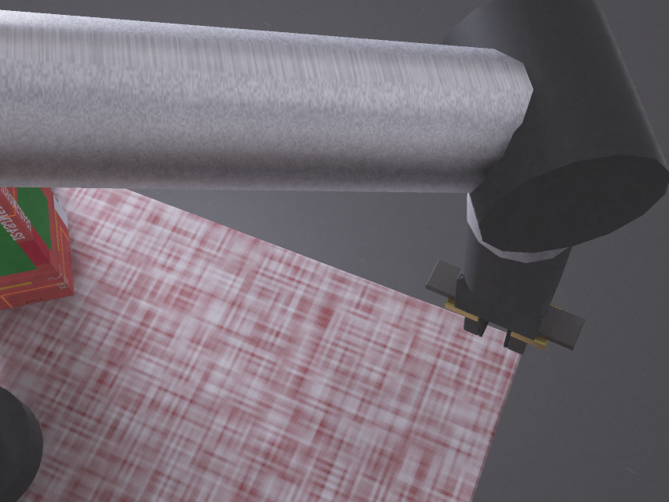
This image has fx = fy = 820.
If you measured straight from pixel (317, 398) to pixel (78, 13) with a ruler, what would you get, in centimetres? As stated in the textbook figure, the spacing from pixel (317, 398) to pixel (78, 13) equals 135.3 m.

Roughly 135.3 centimeters. The 135.3 m figure must have the wrong number or unit.

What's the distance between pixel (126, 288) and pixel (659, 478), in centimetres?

around 96.9 centimeters

